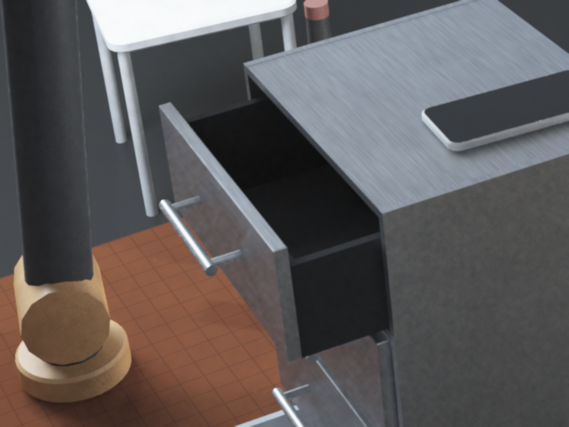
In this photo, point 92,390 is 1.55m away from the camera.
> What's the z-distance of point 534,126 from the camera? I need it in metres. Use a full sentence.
Point 534,126 is at a depth of 1.11m.
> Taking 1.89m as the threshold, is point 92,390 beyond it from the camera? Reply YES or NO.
NO
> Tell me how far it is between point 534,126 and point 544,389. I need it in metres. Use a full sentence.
Point 534,126 and point 544,389 are 0.19m apart.
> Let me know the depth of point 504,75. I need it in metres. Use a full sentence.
In camera coordinates, point 504,75 has a depth of 1.19m.
